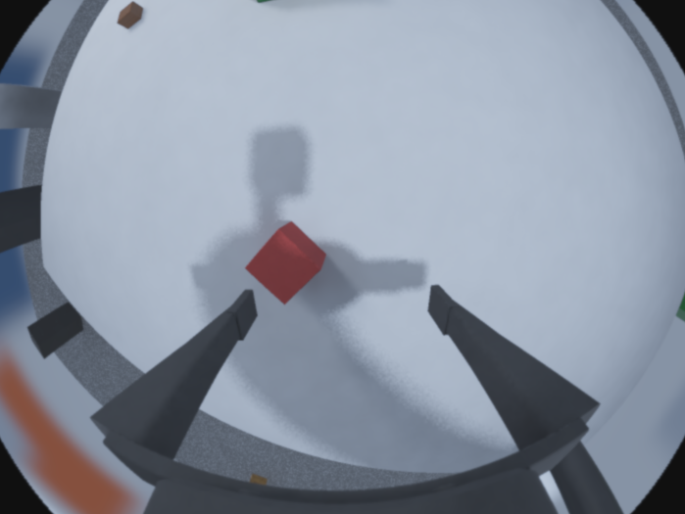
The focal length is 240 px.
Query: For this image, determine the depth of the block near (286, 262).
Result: I'd estimate 15.2cm.
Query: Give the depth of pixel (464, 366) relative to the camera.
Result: Somewhere near 22cm.
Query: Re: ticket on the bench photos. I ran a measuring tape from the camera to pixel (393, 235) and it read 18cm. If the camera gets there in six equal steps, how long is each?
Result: That would be 3cm.
